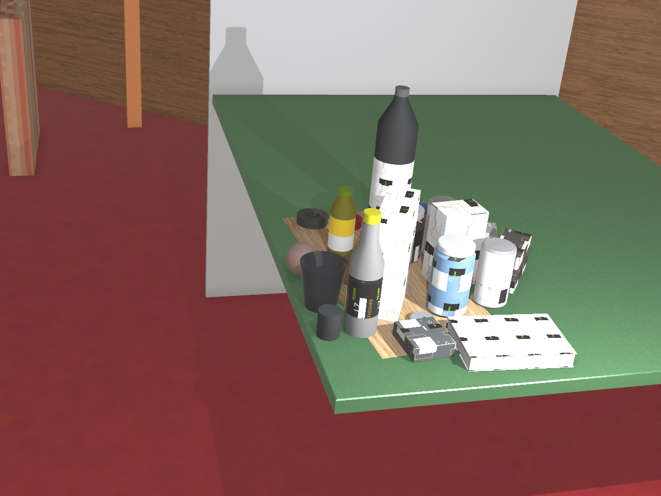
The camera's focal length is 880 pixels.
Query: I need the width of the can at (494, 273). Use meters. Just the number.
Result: 0.06
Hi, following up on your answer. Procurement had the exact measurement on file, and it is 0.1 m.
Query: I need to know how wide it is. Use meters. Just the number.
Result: 0.1
